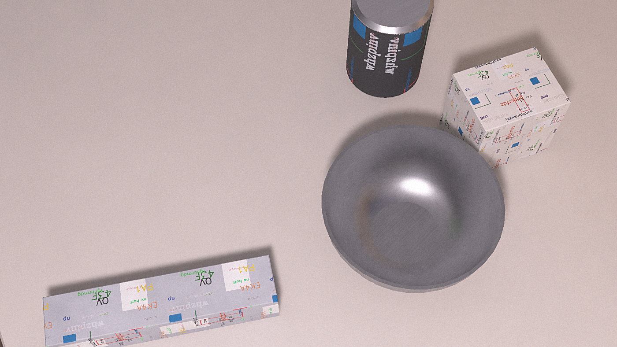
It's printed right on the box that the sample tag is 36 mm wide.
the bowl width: 153 mm
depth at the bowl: 764 mm
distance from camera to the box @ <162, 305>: 684 mm
